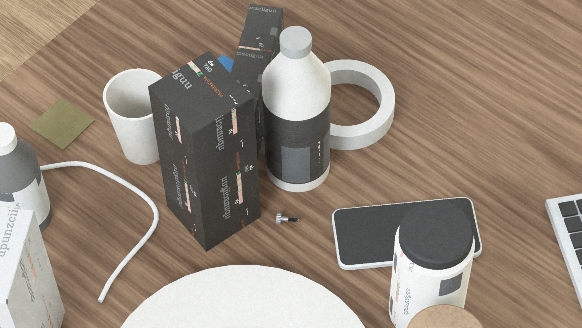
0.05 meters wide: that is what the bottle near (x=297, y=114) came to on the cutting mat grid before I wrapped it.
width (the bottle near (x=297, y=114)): 0.05 meters
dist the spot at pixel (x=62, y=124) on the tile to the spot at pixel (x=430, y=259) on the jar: 0.36 meters
